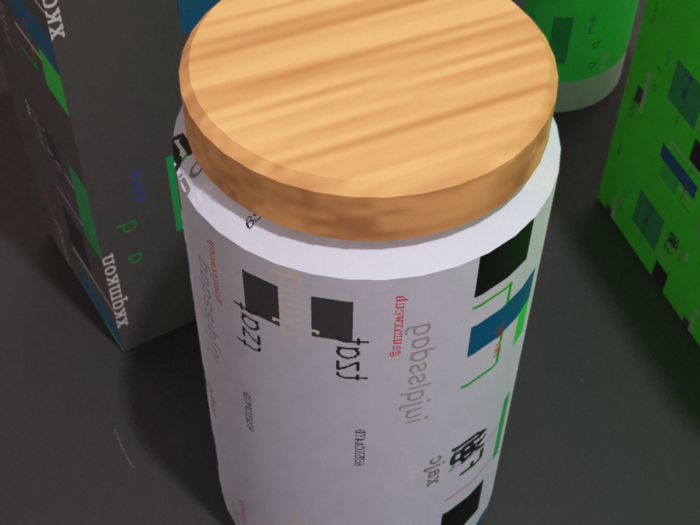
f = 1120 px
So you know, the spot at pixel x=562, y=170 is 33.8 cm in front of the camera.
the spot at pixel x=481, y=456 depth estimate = 22.4 cm
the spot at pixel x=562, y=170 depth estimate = 33.8 cm
